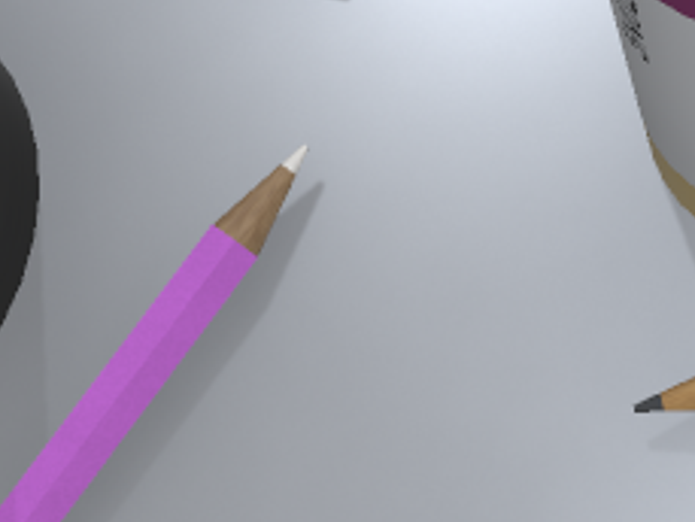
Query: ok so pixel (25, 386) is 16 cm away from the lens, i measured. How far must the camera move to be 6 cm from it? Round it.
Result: 10 cm
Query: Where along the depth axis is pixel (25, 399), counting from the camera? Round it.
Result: about 16 cm
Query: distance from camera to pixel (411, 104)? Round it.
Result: about 15 cm
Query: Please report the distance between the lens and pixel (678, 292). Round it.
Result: about 14 cm
